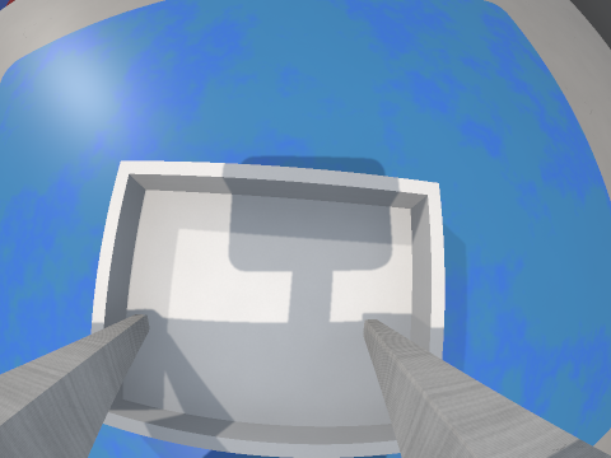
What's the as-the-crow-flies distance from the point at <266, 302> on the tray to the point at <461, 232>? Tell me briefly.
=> approx 95mm
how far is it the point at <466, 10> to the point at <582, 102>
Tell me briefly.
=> roughly 135mm
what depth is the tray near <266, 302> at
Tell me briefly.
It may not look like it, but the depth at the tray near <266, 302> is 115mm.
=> The camera is 115mm from the tray near <266, 302>.
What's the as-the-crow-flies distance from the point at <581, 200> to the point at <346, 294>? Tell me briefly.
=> It comes to 182mm.
